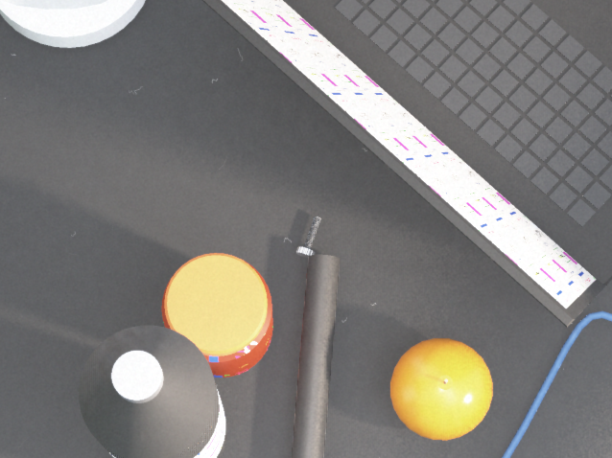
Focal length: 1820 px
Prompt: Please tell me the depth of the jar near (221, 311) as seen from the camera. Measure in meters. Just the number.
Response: 1.31

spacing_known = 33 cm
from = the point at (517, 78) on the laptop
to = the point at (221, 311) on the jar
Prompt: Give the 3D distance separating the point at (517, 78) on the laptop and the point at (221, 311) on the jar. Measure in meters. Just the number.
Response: 0.33

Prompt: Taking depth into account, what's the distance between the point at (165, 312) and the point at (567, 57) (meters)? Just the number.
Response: 0.4

